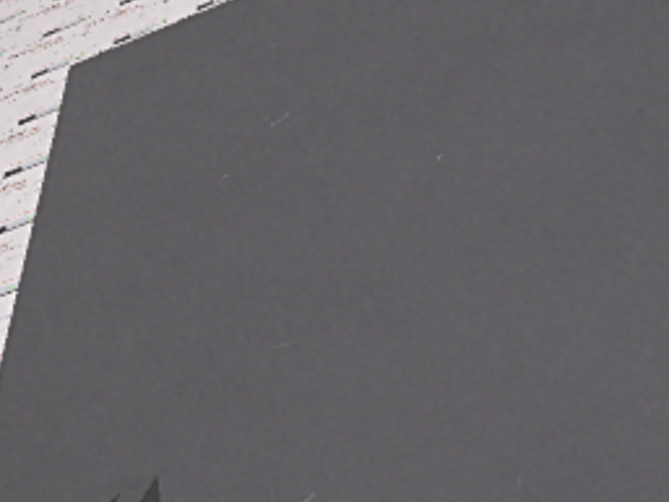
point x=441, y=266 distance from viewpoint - 14.9 inches.
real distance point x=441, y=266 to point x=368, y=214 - 1.9 inches.
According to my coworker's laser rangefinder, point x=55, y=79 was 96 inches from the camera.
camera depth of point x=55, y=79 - 96 inches.
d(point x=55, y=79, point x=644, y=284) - 87.9 inches.
